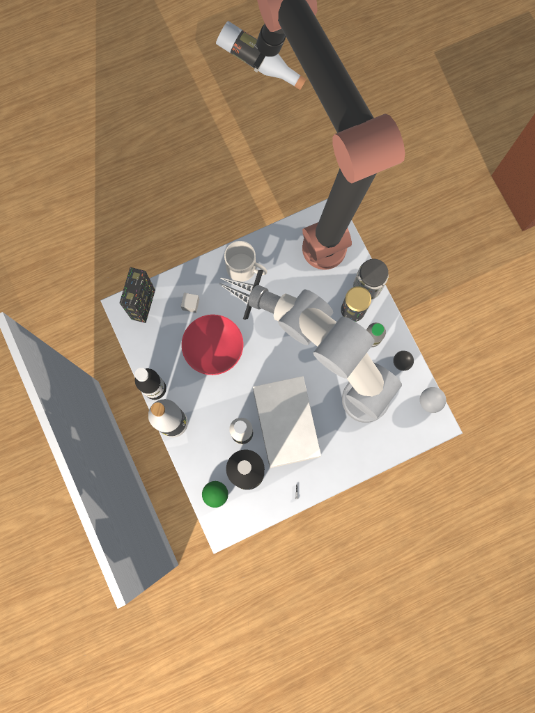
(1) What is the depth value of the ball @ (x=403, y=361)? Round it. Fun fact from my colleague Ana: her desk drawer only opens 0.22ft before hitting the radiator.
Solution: 6ft
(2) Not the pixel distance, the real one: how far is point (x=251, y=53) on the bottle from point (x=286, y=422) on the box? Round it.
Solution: 3ft
